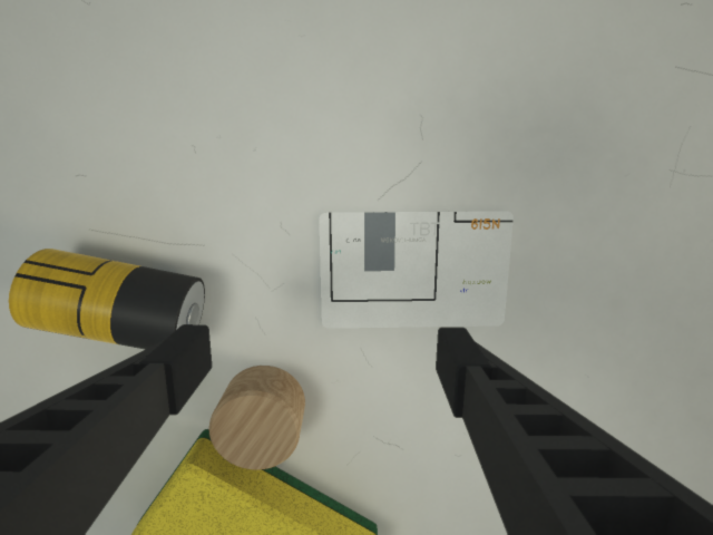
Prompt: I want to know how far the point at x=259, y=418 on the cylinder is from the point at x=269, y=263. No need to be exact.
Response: About 3 in, straight-line.

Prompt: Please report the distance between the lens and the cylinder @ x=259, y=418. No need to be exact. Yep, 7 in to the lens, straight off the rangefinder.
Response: 7 in, going by the figure you gave.

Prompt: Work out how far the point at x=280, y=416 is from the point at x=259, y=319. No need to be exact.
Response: 2 in

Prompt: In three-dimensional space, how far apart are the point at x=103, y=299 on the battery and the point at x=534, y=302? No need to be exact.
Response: I get 8 in.

